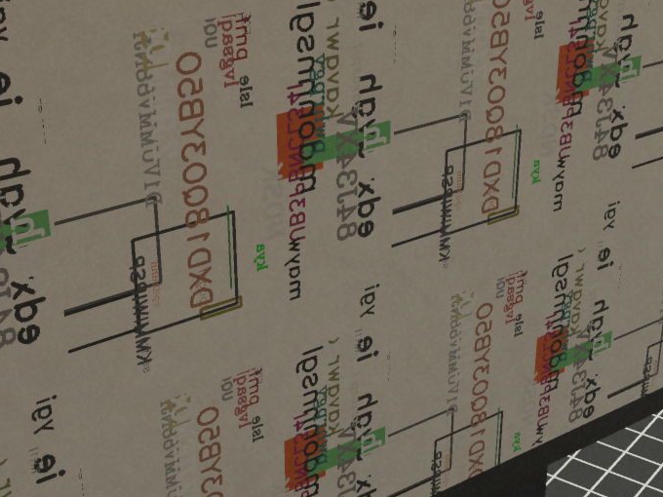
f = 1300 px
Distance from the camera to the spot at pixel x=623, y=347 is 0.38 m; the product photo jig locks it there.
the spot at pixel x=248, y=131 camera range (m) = 0.272
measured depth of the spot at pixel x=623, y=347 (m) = 0.38
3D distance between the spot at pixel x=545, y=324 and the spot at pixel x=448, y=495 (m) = 0.054
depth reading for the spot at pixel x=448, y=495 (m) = 0.357
